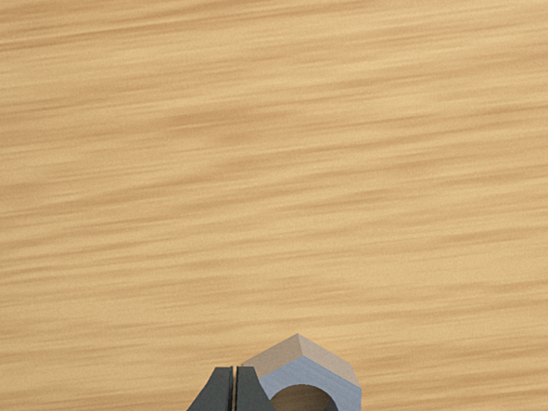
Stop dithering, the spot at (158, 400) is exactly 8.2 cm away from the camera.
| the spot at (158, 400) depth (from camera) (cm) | 8.2 |
